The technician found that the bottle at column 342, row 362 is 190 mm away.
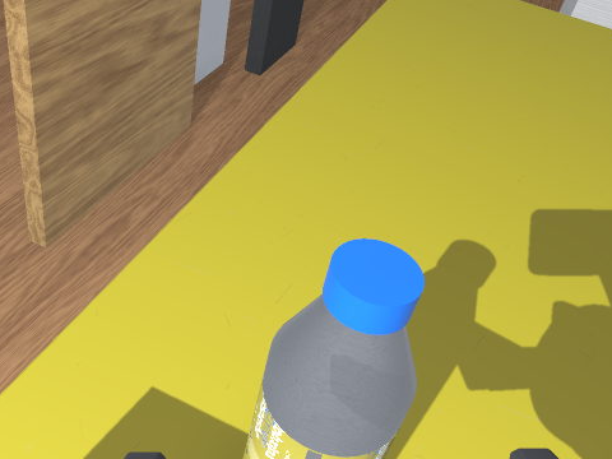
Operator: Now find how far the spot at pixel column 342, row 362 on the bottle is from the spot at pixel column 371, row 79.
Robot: 449 mm
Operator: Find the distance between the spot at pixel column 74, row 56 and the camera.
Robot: 1158 mm
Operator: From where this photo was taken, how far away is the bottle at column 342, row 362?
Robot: 190 mm
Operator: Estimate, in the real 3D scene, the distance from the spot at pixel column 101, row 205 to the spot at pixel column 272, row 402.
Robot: 1322 mm
